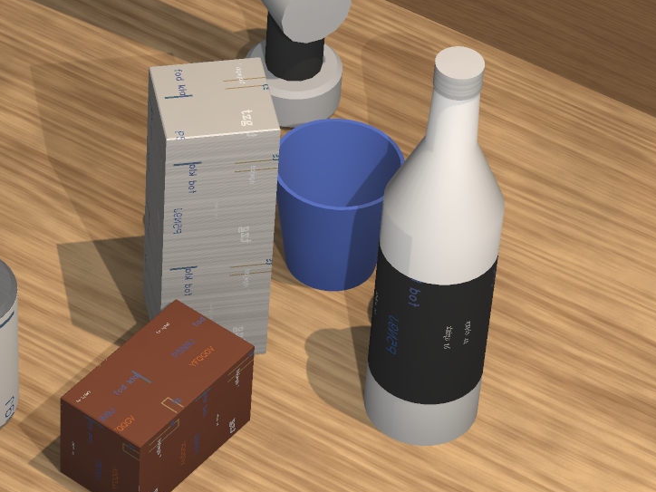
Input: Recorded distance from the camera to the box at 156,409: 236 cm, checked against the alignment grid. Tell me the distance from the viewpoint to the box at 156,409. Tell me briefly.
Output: That's 236 cm.
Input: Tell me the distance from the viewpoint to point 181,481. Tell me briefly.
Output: The depth is 242 cm.
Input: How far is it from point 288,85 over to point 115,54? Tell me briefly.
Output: It comes to 17 cm.
